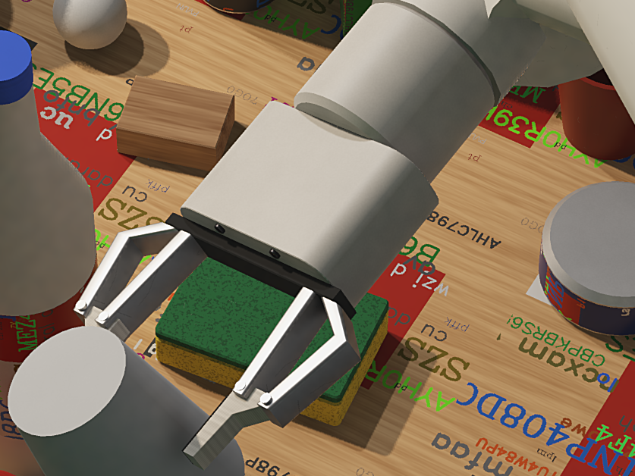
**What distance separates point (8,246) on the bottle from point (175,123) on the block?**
29 cm

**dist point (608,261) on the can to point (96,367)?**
52 cm

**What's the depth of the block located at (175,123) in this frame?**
177 cm

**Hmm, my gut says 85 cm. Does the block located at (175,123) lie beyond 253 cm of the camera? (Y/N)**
N

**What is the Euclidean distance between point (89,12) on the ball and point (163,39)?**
6 cm

